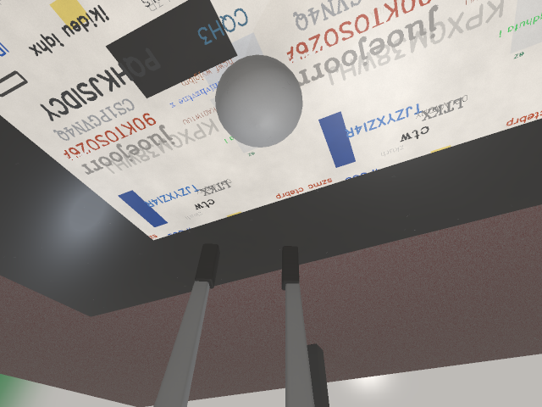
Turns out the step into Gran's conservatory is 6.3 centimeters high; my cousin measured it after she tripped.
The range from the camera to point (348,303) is 235.3 centimeters.
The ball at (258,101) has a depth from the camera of 19.5 centimeters.
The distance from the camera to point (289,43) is 22.7 centimeters.
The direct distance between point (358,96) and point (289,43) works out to 7.6 centimeters.
